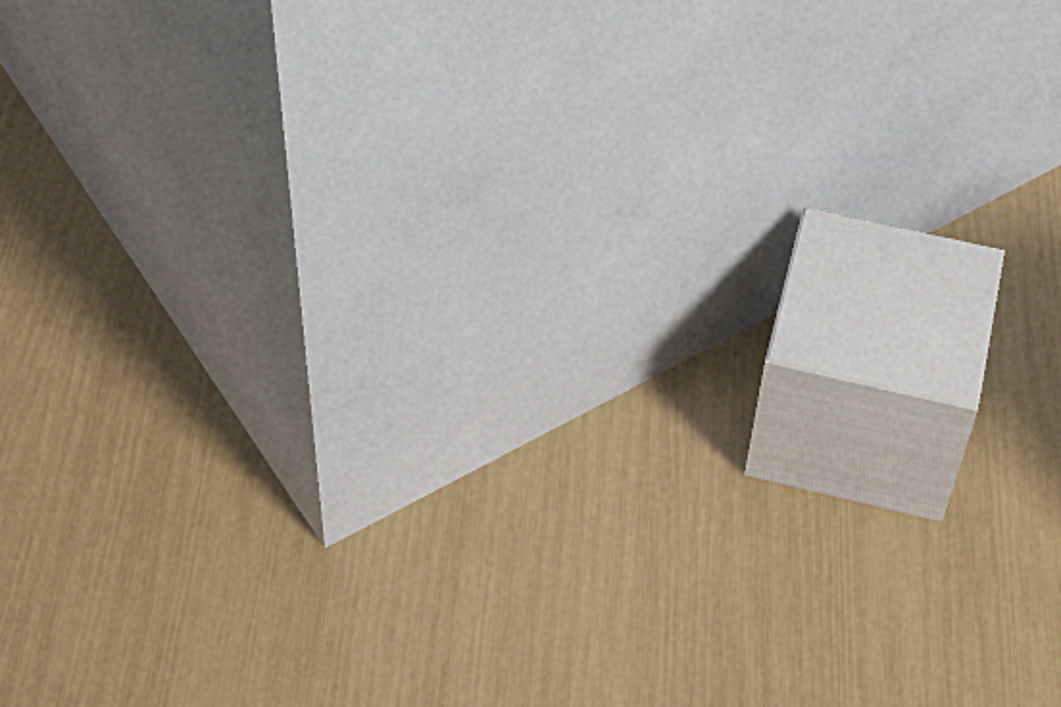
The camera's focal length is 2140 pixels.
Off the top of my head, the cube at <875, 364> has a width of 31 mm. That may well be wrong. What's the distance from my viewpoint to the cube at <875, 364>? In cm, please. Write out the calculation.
Physical size ~ 4.6 cm
Edges: (770, 338), (980, 387)
Apparent size = sqrt((980 - 770)**2 + (387 - 338)**2) = 216 px
Distance = focal length * physical size / apparent size = 2140 * 4.6 / 216 = 45.6 cm
